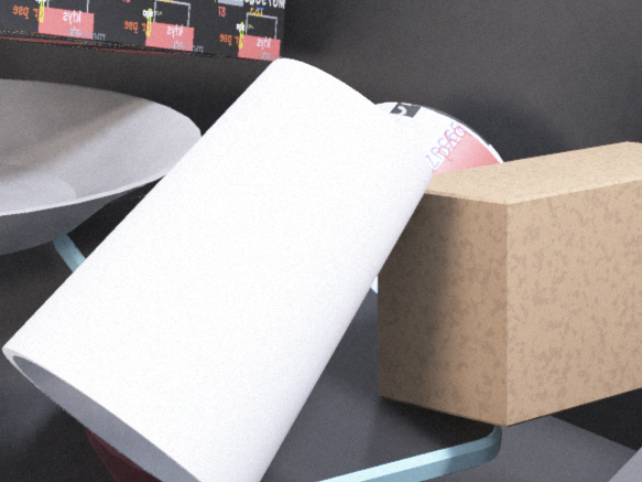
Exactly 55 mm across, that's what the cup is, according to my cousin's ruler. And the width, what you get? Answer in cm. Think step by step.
Real size: about 5.5 cm (given)
So the width is 5.5 cm.
